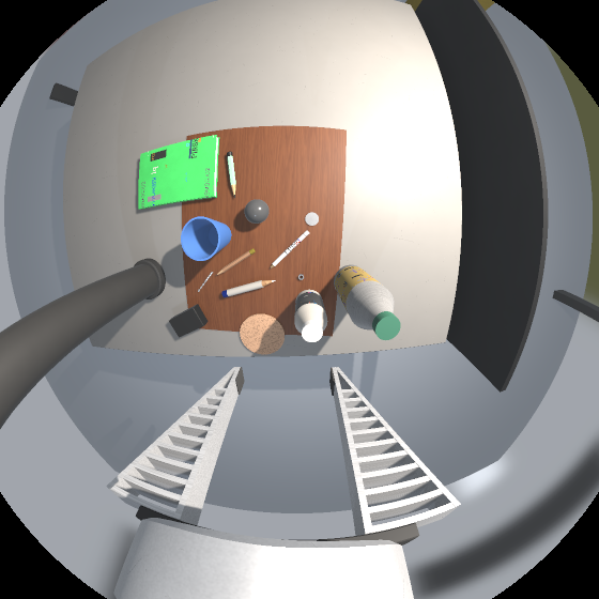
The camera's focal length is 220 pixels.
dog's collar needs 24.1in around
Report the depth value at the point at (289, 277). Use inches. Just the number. 16.4
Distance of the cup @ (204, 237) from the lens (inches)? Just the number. 14.7
